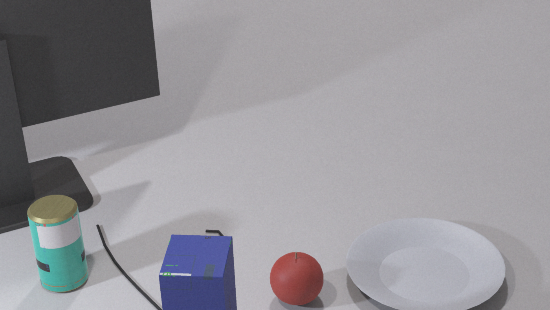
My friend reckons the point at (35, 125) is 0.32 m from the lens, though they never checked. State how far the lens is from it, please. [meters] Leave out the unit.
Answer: 1.74
